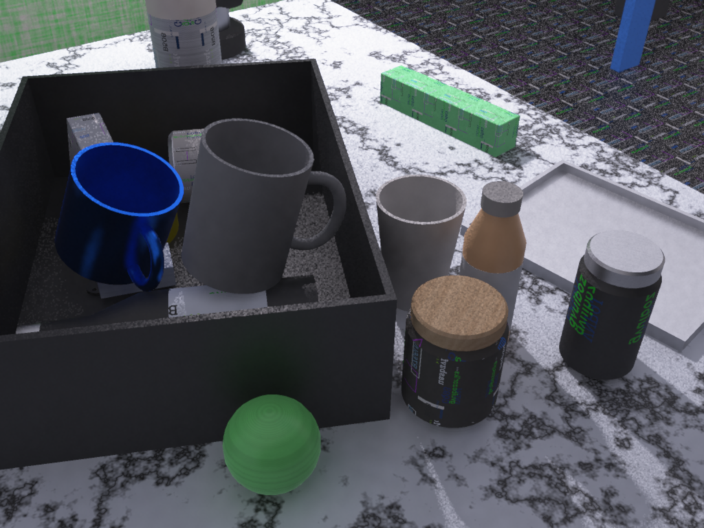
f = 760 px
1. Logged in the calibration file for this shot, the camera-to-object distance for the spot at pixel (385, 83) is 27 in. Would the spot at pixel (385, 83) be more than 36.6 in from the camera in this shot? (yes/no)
No.
